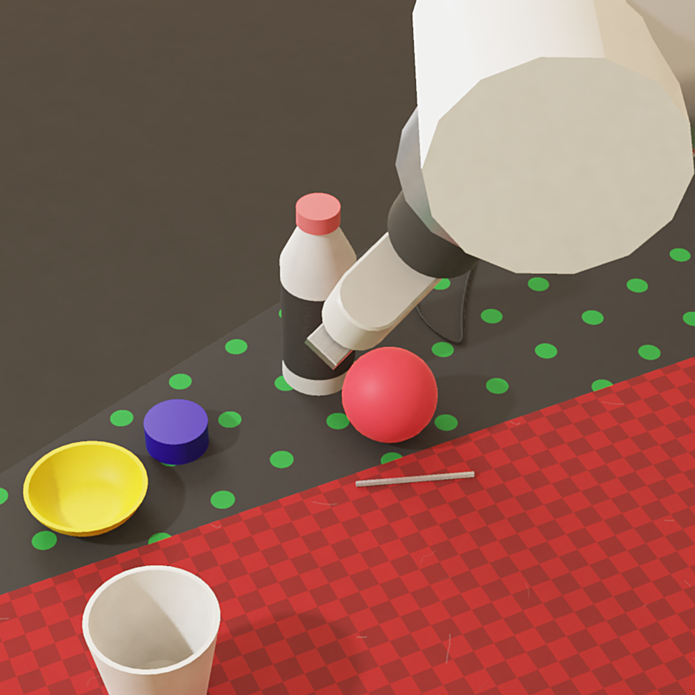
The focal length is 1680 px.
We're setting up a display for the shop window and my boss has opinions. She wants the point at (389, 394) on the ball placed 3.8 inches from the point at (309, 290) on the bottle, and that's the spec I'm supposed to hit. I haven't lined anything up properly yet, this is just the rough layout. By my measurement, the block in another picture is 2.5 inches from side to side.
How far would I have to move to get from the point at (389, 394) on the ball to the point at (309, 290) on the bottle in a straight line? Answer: 3.6 inches.
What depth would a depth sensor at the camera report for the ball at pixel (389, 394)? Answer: 44.9 inches.
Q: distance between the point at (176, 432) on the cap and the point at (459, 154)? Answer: 24.4 inches.
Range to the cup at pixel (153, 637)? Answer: 40.5 inches.
